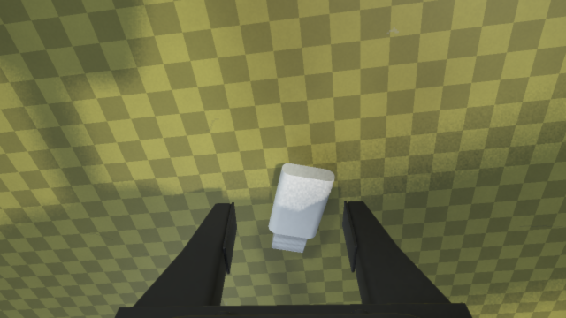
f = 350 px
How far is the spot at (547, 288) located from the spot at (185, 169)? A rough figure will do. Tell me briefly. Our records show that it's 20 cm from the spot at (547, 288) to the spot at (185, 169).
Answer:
You said it's 20 cm.
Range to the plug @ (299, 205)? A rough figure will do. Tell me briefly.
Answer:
The camera is 15 cm from the plug @ (299, 205).
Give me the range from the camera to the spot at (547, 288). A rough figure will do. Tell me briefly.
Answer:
The depth is 19 cm.
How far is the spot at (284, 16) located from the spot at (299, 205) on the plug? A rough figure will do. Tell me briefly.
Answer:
Straight line: 8 cm.
